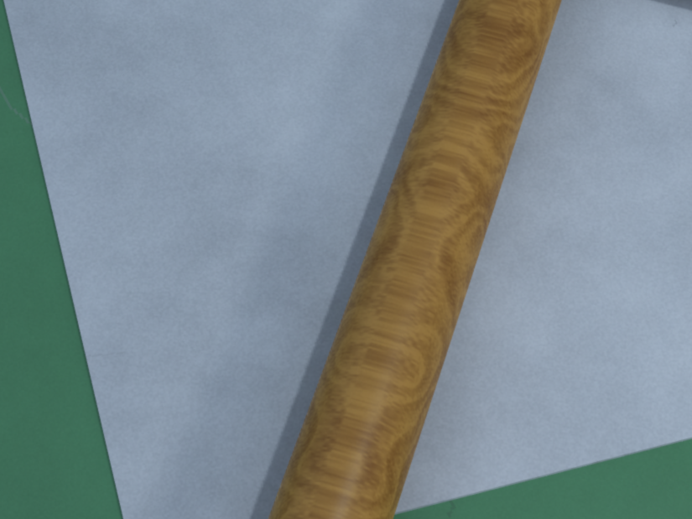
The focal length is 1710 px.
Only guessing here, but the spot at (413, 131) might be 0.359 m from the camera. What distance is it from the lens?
0.407 m
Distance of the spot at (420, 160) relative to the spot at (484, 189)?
0.016 m
